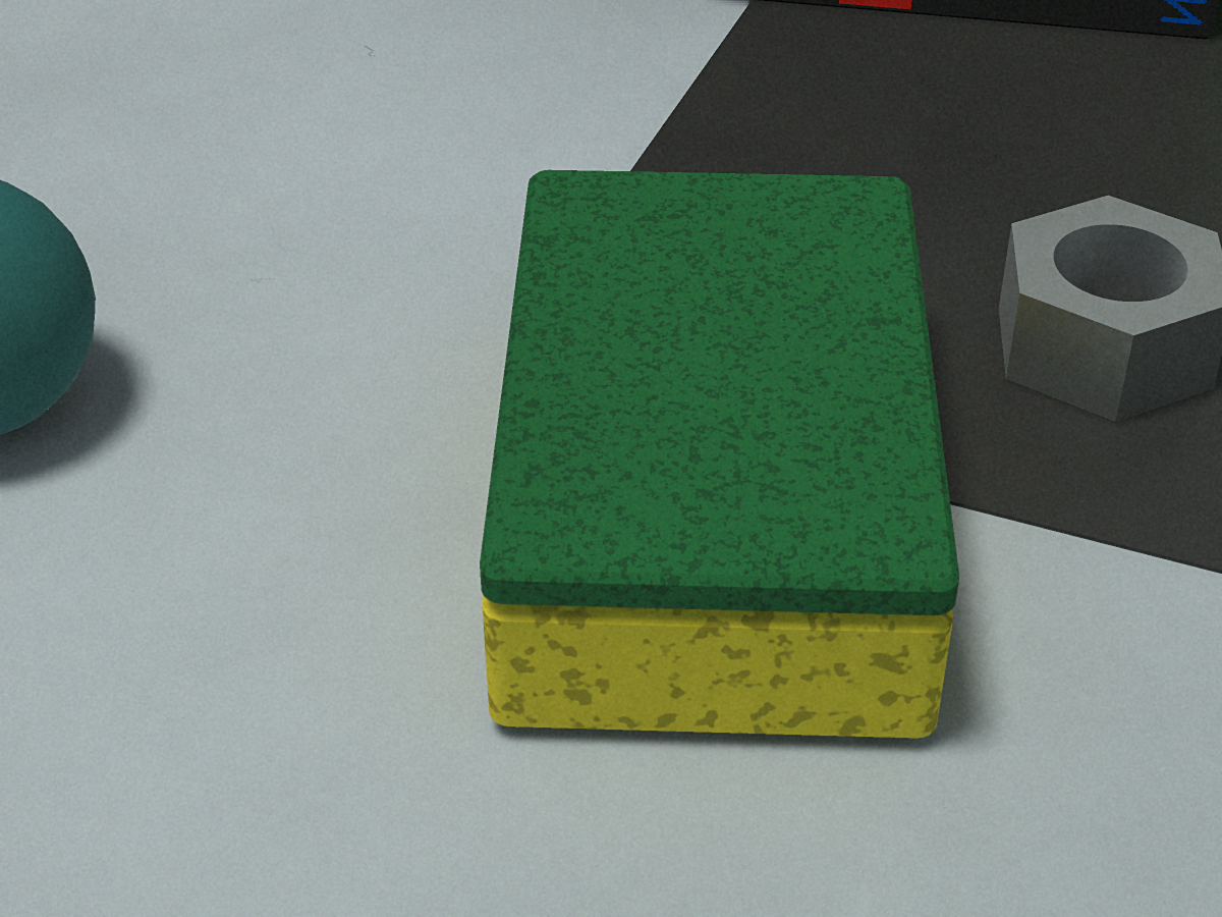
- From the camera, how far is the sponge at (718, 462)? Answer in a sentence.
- The depth of the sponge at (718, 462) is 25.8 cm.
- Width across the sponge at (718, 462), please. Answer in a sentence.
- In reality, the sponge at (718, 462) is 5.8 cm wide.
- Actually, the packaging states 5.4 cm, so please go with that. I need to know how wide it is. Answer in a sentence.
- The sponge at (718, 462) measures 5.4 cm across.
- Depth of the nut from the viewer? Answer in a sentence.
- The camera is separated from the nut by 28.2 cm.
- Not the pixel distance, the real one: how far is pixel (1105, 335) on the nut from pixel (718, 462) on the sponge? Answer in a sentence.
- The direct distance between pixel (1105, 335) on the nut and pixel (718, 462) on the sponge works out to 7.1 cm.
